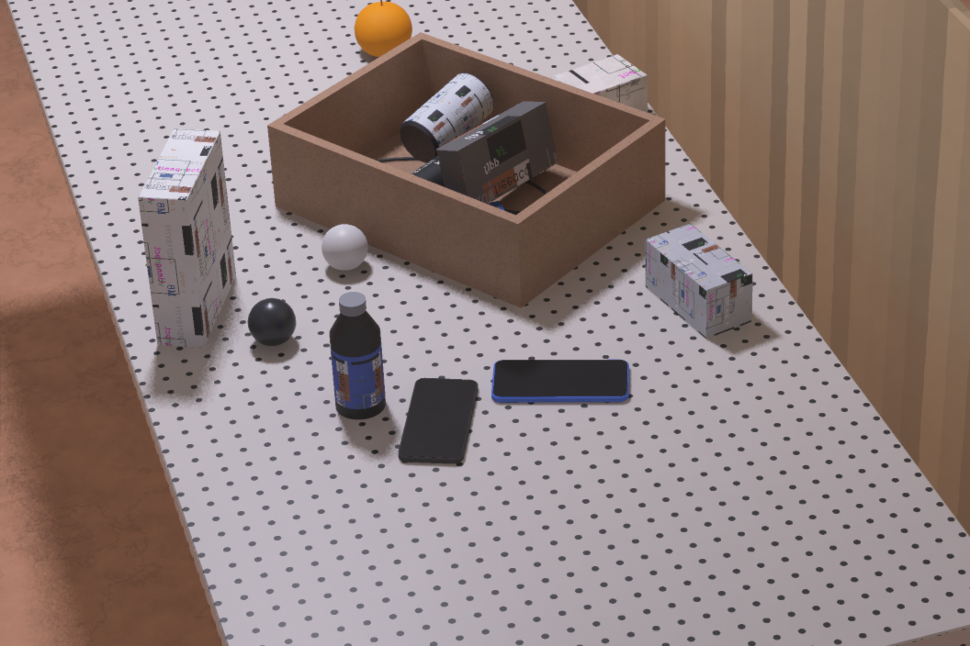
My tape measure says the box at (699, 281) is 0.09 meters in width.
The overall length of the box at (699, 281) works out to 0.15 meters.
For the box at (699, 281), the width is 0.09 meters.
